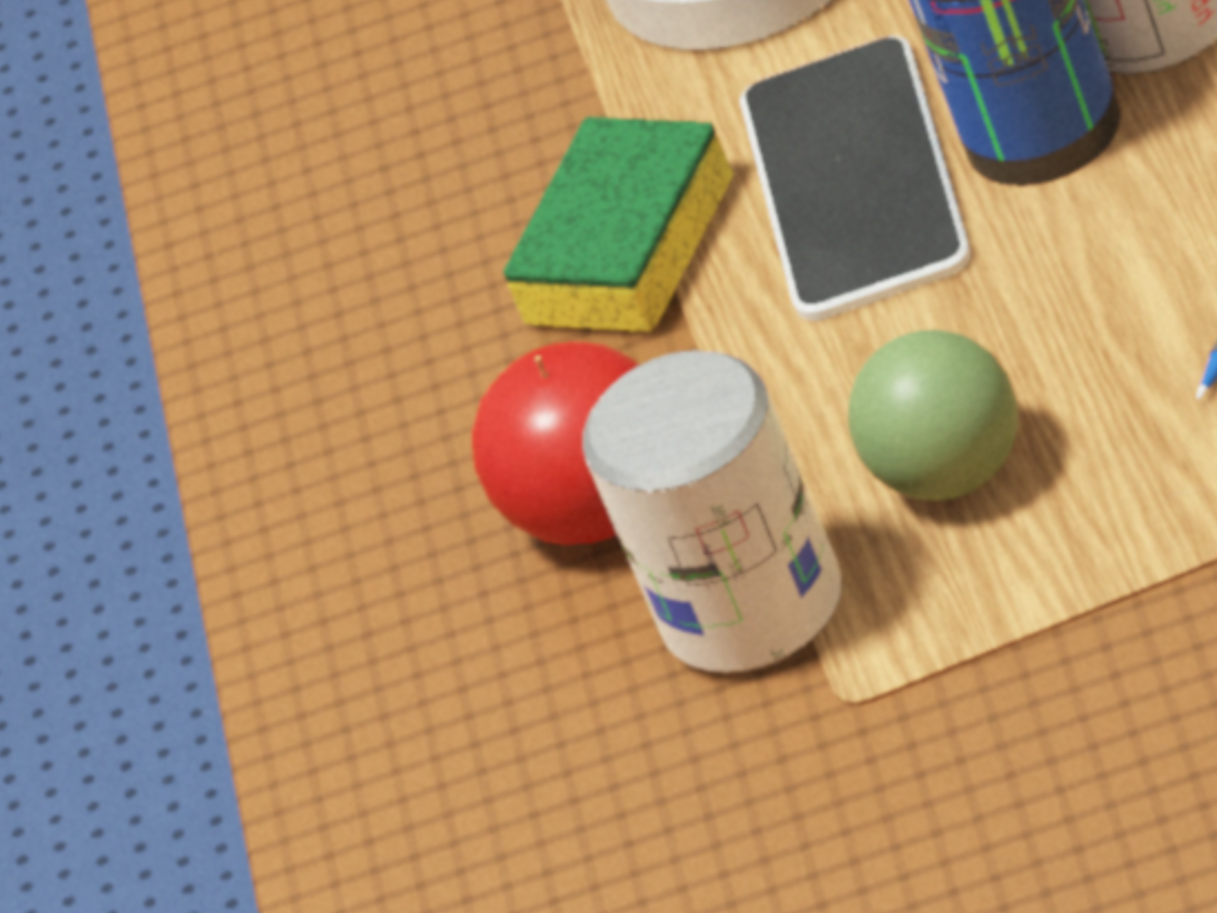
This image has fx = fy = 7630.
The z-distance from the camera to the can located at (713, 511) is 2.9 m.
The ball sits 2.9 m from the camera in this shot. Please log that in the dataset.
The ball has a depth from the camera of 2.9 m.
